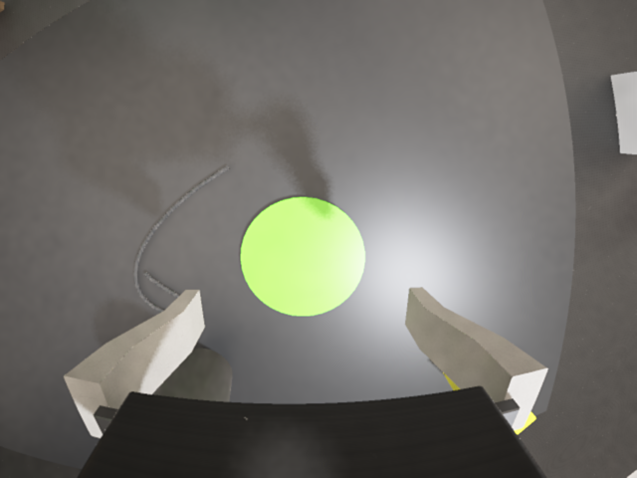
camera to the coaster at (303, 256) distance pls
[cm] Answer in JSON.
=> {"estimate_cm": 25.6}
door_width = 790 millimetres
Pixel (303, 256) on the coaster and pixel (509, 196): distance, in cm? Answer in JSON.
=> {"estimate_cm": 18.9}
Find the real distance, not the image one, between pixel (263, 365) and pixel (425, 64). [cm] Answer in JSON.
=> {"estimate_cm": 29.8}
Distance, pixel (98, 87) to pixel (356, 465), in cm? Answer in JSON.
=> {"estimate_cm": 31.1}
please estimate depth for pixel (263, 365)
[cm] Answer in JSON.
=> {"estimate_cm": 28.5}
